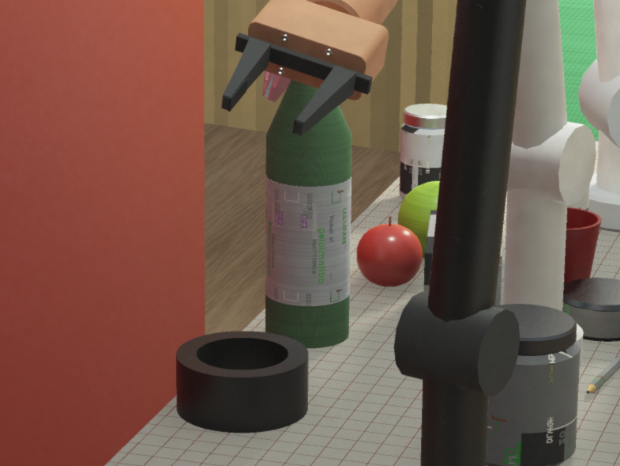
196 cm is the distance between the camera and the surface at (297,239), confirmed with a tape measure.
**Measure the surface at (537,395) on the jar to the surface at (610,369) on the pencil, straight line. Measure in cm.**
23 cm

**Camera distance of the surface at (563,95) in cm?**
186 cm

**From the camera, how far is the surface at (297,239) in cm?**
196 cm

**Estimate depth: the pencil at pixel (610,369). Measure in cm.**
192 cm

